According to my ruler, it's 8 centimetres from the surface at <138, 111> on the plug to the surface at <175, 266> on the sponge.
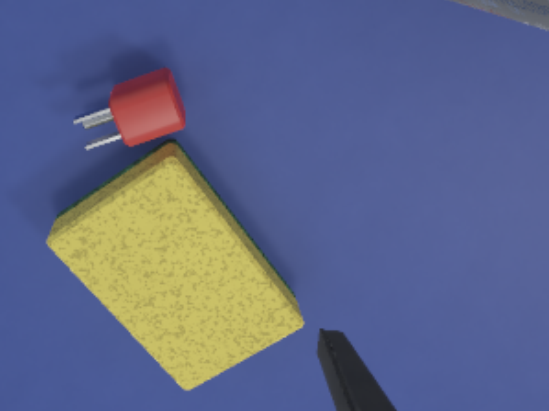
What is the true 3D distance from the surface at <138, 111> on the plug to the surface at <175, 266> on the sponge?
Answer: 8 centimetres
